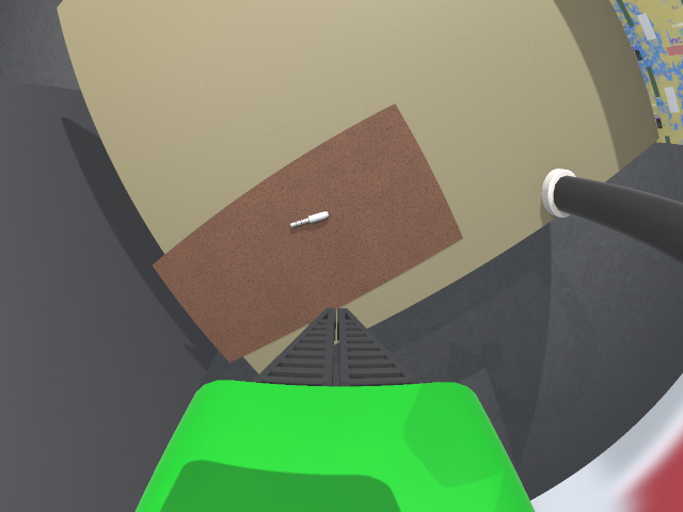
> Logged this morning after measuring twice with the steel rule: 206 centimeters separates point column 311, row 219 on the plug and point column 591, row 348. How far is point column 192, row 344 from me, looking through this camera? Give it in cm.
72 centimeters
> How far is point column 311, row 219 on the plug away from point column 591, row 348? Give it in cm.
206 centimeters
